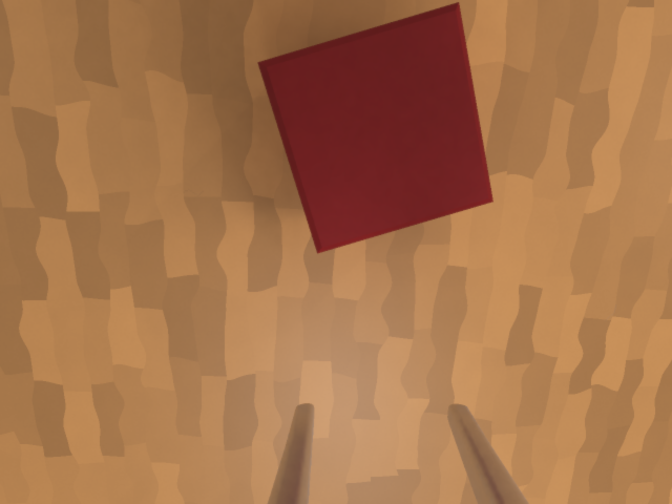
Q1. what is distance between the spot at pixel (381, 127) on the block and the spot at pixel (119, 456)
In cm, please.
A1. Roughly 13.6 cm

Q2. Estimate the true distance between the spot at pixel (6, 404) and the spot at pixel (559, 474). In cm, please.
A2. Roughly 18.9 cm

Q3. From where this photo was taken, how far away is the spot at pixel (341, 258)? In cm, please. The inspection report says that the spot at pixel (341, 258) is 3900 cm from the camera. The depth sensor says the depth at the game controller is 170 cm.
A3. 3900 cm can't be right. It looks like about 12.8 cm.

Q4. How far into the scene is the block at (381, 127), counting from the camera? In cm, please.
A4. Roughly 8.1 cm

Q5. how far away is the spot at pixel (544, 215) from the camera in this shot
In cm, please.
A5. Roughly 12.9 cm

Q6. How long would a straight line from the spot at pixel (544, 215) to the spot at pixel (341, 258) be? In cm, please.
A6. Roughly 6.2 cm

